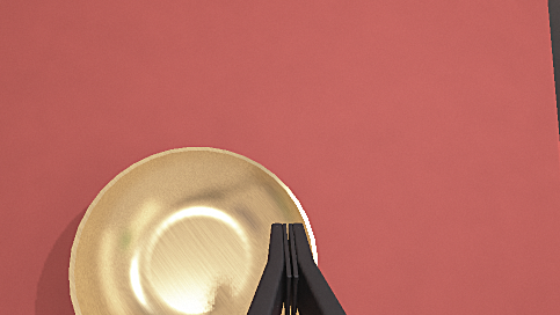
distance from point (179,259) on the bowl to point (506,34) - 0.524 m
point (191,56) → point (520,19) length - 0.483 m
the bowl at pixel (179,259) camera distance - 0.272 m
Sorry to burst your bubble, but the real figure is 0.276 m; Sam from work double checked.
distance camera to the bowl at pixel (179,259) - 0.276 m
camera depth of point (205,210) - 0.299 m
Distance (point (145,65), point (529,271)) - 0.415 m
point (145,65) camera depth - 0.351 m
